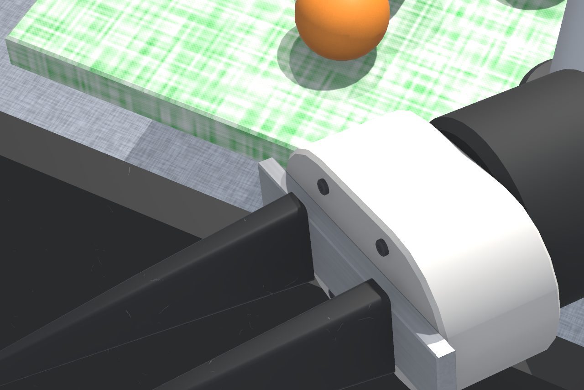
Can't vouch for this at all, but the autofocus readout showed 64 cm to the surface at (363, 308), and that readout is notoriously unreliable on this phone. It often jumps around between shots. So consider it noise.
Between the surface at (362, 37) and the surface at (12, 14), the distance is 140 cm.
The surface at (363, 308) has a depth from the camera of 37 cm.
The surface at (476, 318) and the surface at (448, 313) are 1 cm apart.
